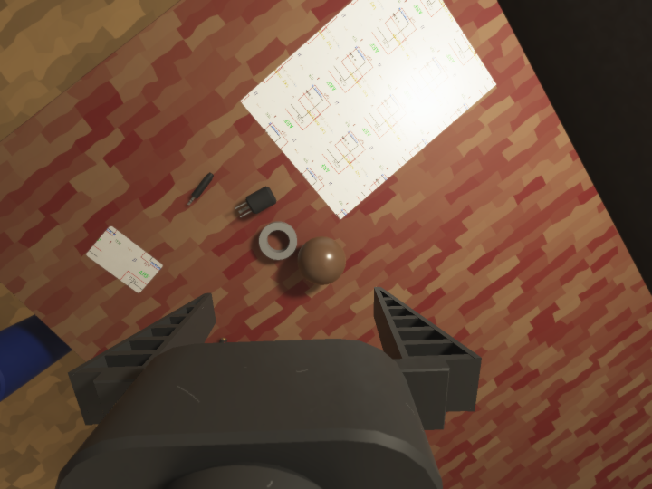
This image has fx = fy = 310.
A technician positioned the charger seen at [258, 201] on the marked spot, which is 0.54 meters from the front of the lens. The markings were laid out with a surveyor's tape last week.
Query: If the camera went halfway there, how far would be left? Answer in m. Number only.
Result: 0.27
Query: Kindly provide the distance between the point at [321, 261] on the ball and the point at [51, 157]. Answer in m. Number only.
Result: 0.497
